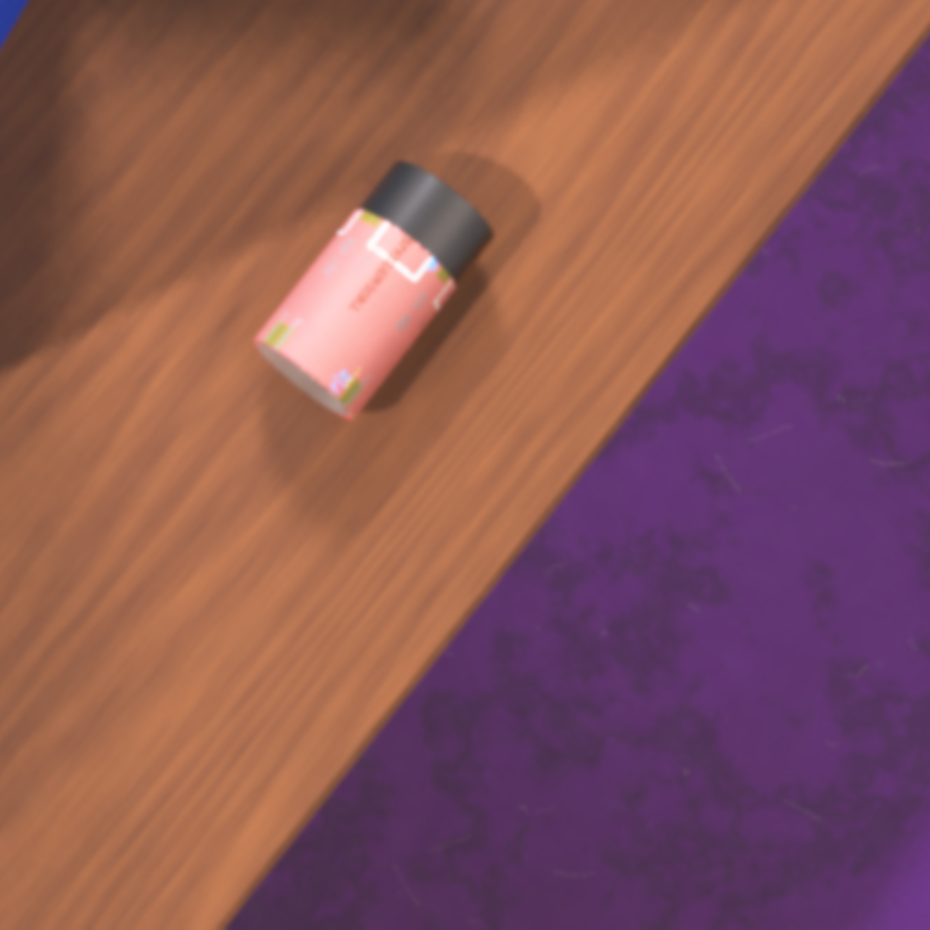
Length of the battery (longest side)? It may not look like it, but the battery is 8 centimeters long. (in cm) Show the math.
Actual span = 8.0 cm (given)
Answer: 8.0 cm
